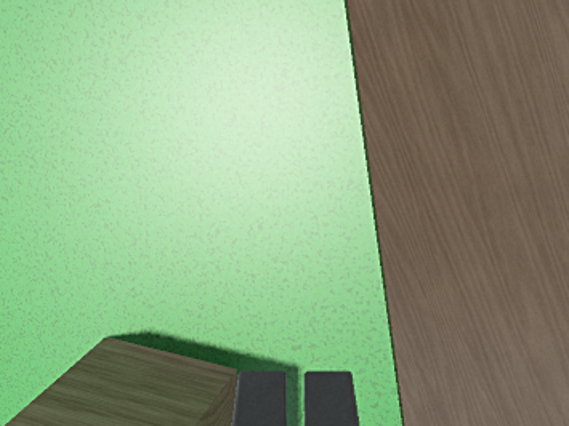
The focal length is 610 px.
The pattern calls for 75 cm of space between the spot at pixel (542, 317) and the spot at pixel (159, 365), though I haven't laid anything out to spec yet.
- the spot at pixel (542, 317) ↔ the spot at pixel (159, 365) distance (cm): 96.4
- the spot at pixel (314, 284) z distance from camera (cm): 19.1
